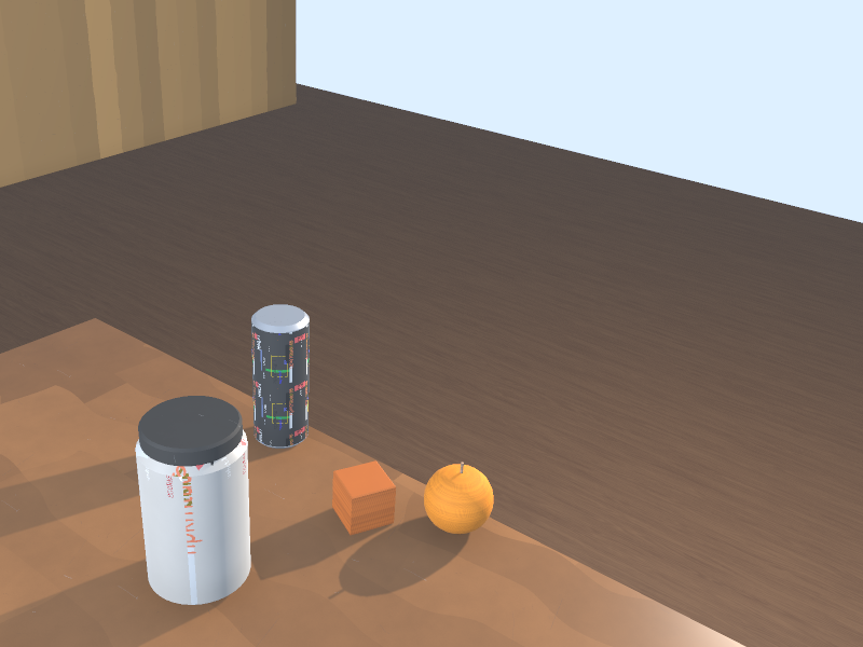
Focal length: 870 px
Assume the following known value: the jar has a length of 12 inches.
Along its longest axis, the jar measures 12 inches.
